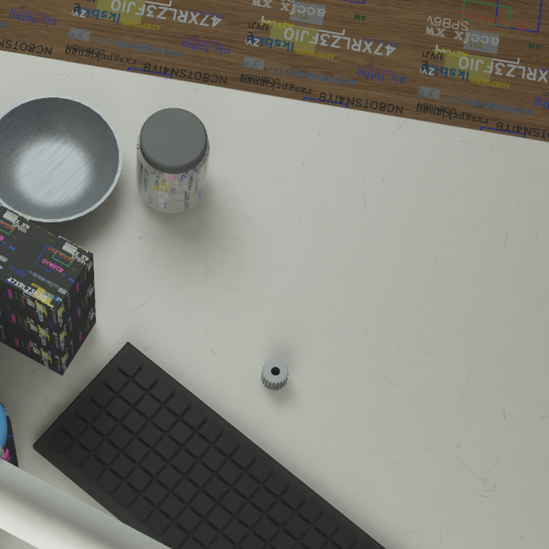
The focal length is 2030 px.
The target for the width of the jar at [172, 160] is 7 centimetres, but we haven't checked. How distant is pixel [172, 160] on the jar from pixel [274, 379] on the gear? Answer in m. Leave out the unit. 0.22
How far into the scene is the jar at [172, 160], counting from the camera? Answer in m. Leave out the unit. 1.82
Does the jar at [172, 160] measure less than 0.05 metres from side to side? no
